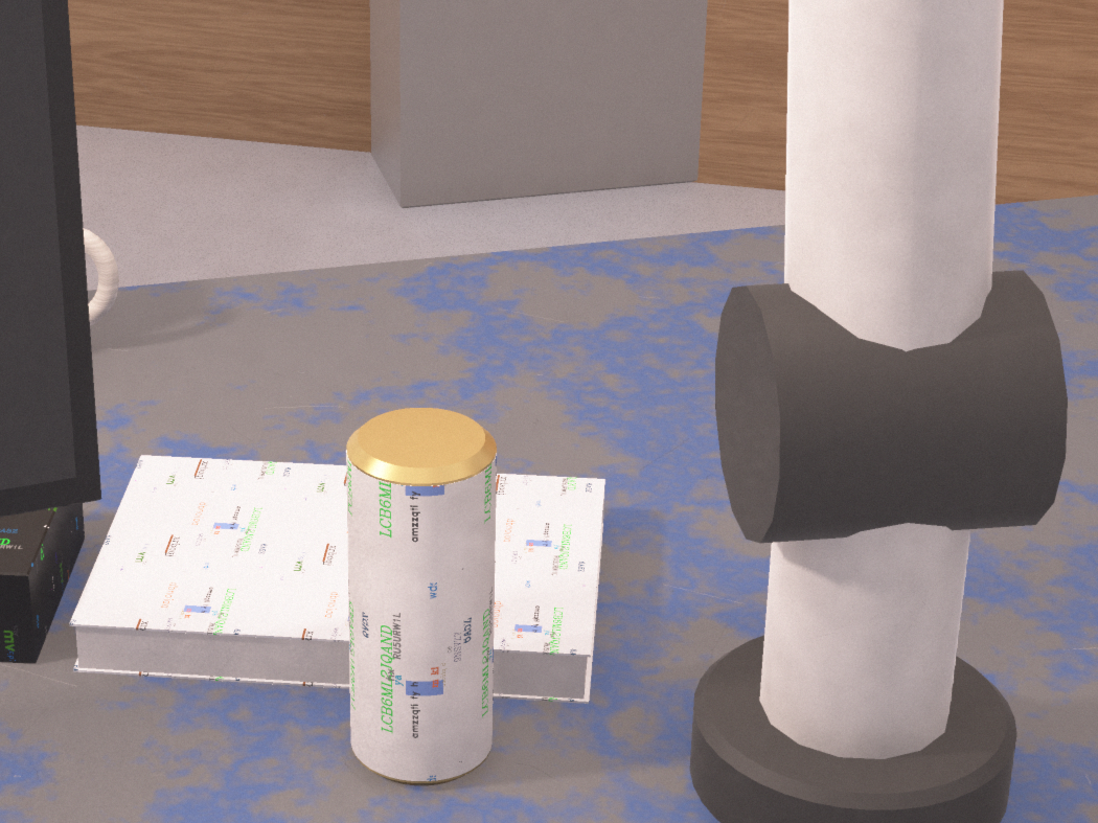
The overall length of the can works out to 0.14 m.
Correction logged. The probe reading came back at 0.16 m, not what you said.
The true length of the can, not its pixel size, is 0.16 m.
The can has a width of 0.06 m.
